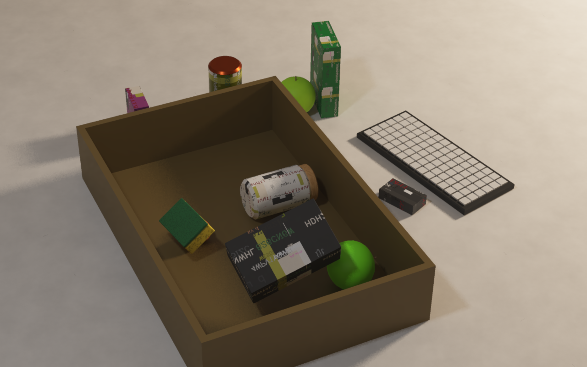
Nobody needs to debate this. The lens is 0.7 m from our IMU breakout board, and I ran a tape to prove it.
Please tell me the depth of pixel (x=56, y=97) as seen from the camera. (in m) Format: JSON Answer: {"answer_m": 2.49}
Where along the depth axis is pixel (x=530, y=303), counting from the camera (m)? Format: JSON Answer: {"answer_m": 2.03}
